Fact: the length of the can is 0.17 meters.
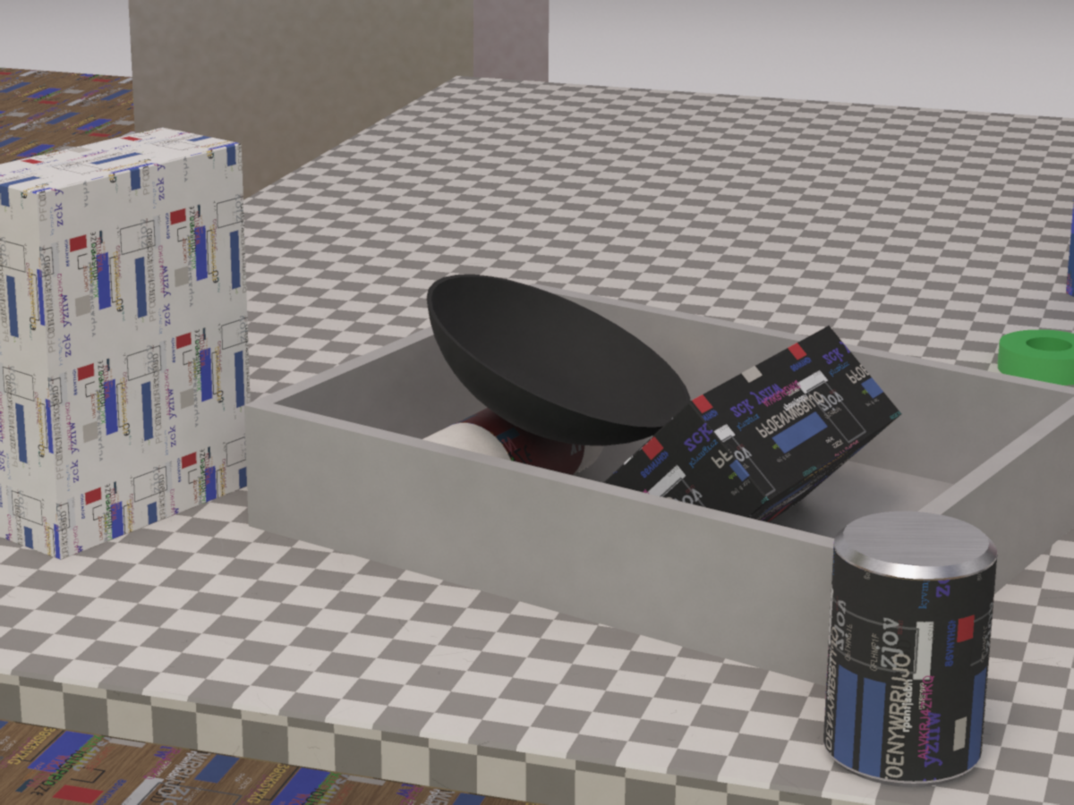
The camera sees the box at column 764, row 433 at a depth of 1.69 meters.
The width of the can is 0.1 meters.
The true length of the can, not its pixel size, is 0.17 meters.
